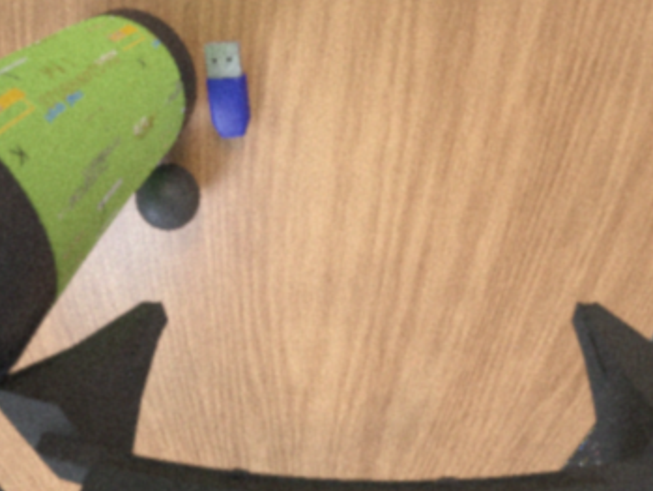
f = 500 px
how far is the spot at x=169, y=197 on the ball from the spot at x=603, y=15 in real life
16.6 centimeters.
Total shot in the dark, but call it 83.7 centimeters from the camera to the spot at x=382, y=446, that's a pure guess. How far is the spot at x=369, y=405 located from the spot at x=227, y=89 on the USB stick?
18.7 centimeters.
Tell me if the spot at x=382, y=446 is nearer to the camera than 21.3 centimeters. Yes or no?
No.
